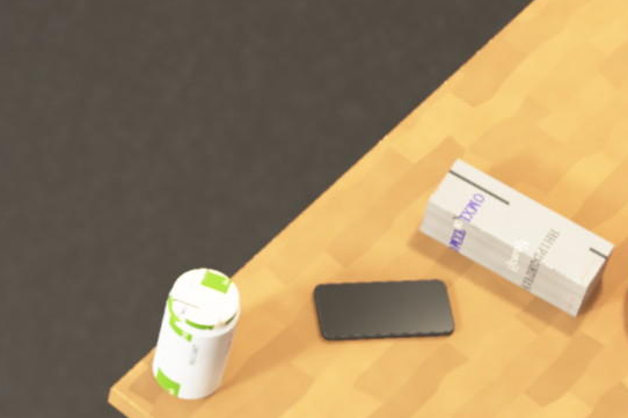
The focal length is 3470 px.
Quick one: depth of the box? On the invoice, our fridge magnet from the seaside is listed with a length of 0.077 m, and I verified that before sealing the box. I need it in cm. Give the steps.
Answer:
Actual size: about 20.5 cm
Edge pixels: (434, 192), (597, 282)
Size in pixels = sqrt((597 - 434)^2 + (282 - 192)^2) = 186 px
Depth = focal length * actual size / size in pixels = 3470 * 20.5 / 186 = 382.4 cm
